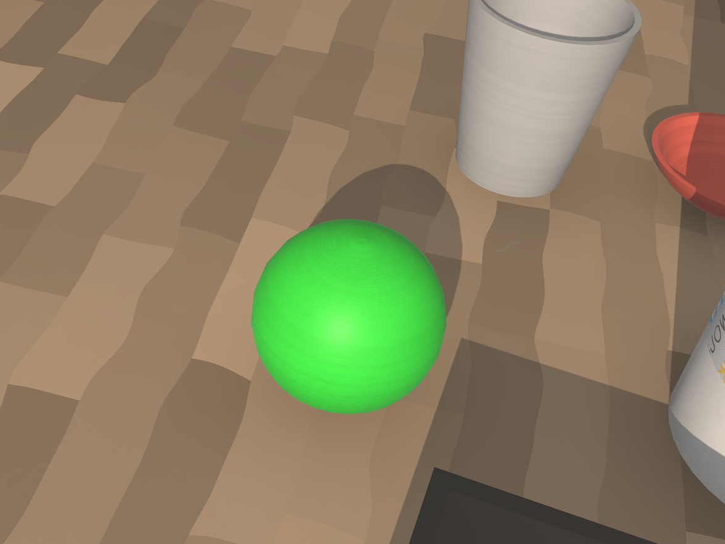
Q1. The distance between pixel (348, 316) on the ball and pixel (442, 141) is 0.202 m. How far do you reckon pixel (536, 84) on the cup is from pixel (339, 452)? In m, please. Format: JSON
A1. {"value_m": 0.177}

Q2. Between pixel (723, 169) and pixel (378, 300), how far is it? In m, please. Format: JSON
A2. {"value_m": 0.264}

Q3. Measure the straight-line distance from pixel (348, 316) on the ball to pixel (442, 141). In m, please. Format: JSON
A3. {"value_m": 0.202}

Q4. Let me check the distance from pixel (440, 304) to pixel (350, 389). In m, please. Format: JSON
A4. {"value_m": 0.041}

